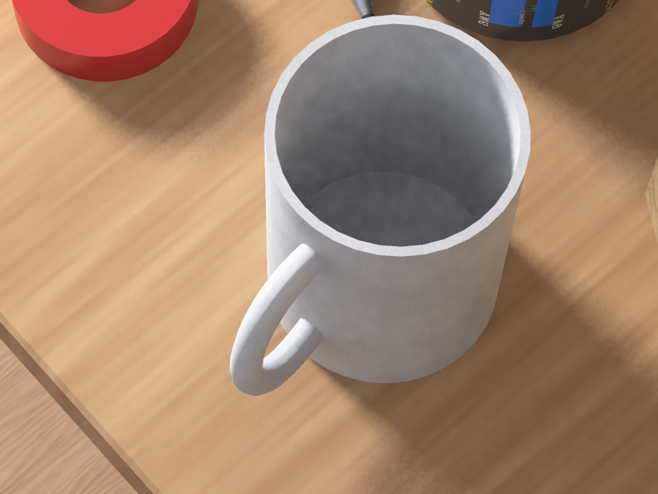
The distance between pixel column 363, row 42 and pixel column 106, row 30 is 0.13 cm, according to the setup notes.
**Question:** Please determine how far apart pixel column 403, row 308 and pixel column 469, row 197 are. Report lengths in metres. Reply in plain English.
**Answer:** Roughly 0.085 meters.

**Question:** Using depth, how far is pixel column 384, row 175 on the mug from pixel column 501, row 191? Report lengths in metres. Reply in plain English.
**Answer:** It's about 0.067 meters.

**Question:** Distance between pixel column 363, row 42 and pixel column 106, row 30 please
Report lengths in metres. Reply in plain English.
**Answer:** About 0.127 meters, going by the photo. Is 0.13 cm a typo?

